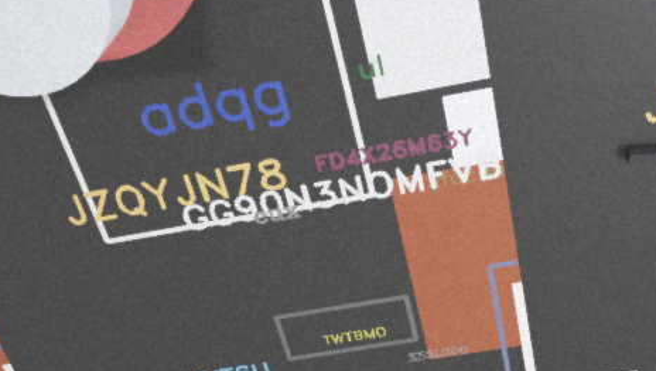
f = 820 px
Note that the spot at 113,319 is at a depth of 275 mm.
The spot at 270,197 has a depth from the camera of 248 mm.
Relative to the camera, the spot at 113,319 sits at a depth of 275 mm.
